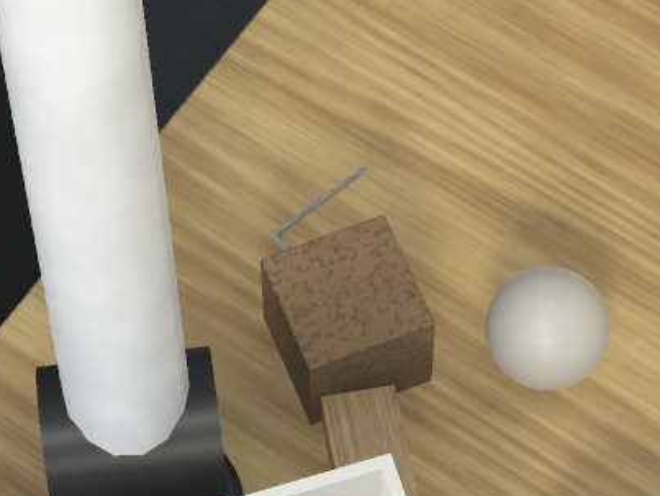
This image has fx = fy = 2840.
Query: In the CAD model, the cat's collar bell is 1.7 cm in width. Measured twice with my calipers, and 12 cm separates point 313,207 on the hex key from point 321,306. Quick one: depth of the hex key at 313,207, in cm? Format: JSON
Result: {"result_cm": 160.5}
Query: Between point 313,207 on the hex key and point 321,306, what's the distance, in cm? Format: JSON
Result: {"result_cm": 12}
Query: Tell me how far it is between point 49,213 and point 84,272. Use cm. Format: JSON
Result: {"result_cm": 3.7}
